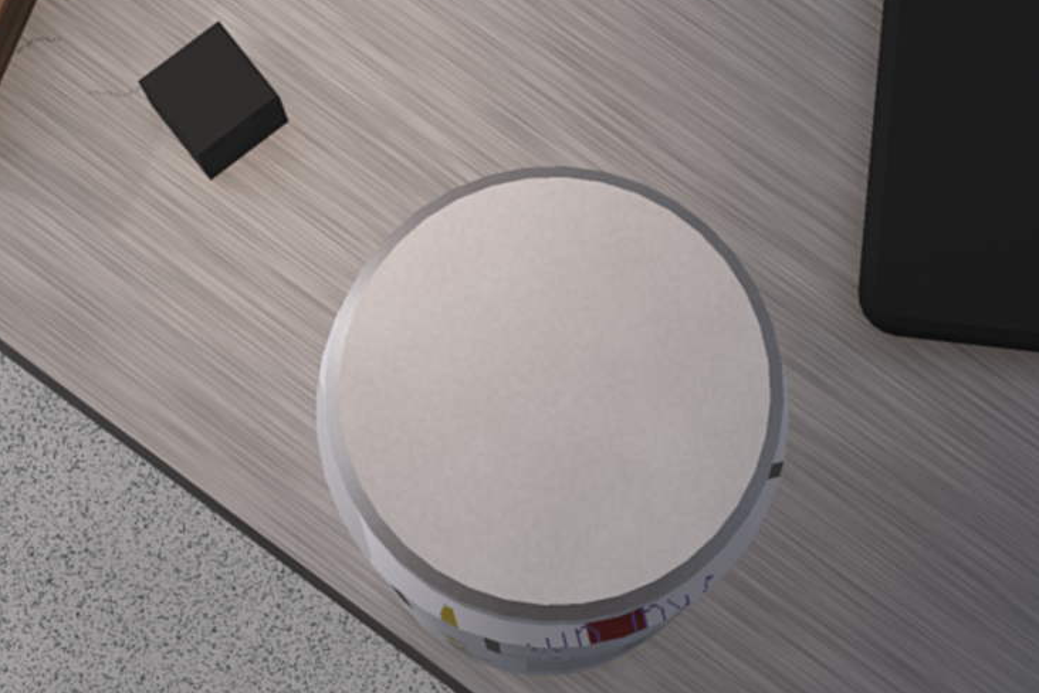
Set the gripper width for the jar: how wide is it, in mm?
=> 65 millimetres
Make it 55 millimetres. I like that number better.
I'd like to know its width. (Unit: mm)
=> 65 millimetres
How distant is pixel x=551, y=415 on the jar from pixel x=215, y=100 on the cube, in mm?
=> 166 millimetres
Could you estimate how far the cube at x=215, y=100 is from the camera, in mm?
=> 461 millimetres
